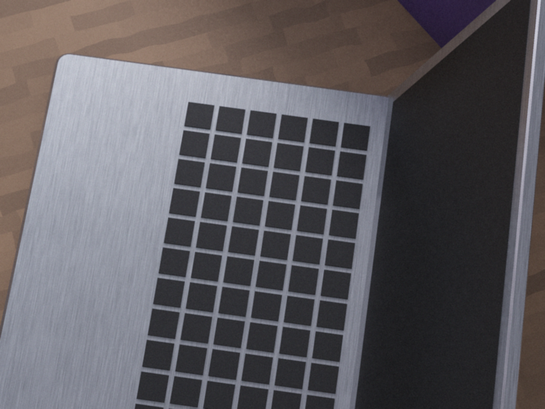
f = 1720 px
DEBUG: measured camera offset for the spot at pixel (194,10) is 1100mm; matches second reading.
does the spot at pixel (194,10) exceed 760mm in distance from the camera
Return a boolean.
true

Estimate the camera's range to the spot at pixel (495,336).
830mm

